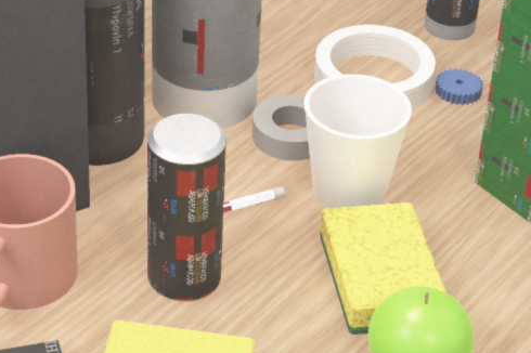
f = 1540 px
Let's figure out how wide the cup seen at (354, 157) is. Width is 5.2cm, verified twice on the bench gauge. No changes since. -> 5.2cm
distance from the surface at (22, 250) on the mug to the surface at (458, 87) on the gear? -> 32.7cm
